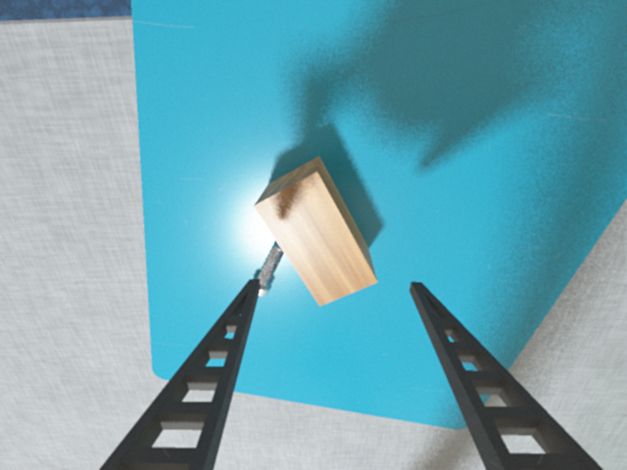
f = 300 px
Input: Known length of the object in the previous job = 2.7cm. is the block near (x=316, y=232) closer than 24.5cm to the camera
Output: yes
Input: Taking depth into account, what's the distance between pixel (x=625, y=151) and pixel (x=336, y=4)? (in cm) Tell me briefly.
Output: Looks like 19cm.
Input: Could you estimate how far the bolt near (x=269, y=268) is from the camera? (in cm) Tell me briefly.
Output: The depth is 20.9cm.
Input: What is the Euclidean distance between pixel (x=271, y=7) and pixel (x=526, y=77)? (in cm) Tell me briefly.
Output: About 14.3cm, straight-line.
